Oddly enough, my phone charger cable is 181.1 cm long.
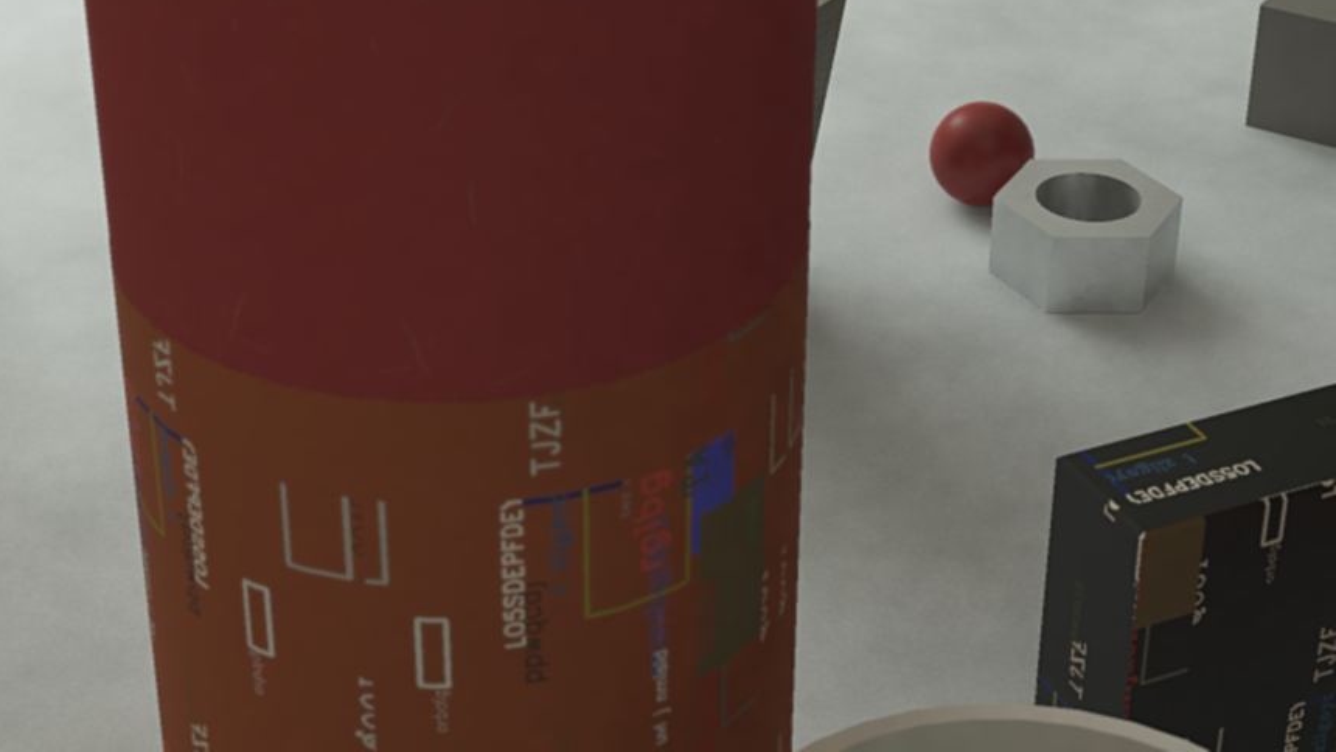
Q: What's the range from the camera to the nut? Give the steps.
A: Actual span ≈ 4.3 cm
Endpoints: (991, 236), (1178, 236)
Apparent span = 1178 − 991 = 187 px
Focal length ≈ 2640 px
Depth = focal length × actual span ÷ apparent span = 2640 × 4.3 ÷ 187 = 60.7 cm
